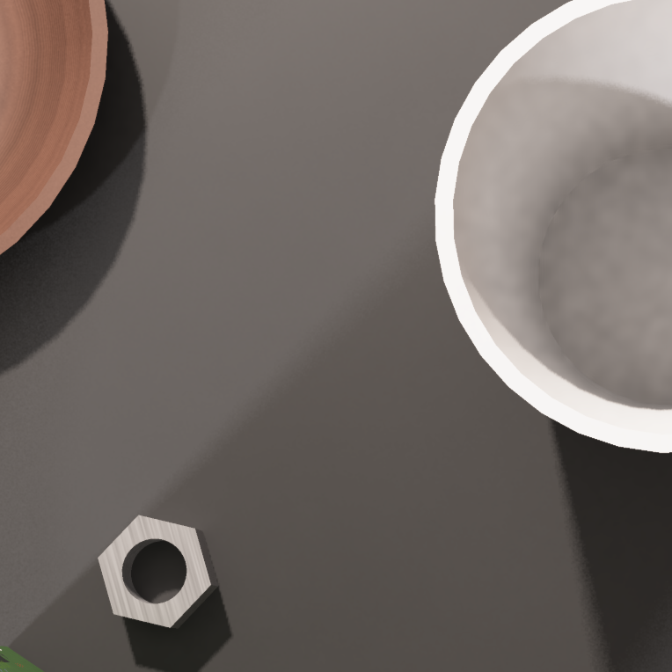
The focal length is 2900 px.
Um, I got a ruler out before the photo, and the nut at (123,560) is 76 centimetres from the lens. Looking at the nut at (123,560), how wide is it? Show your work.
Depth = 76.0 cm (your figure)
Edges: (98, 557), (217, 586)
Size in the image = sqrt((217 - 98)^2 + (586 - 557)^2) = 122 px
Real size = depth * size in the image / focal length = 76.0 * 122 / 2900 = 3.2 cm
